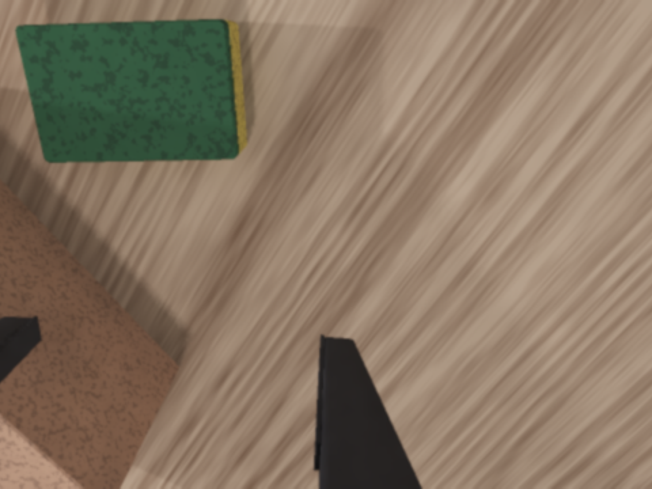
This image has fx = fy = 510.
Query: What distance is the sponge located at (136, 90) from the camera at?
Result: 0.213 meters
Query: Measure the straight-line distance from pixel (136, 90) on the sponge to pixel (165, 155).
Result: 0.029 meters
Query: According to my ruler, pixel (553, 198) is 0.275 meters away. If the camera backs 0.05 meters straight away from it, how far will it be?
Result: 0.325 meters
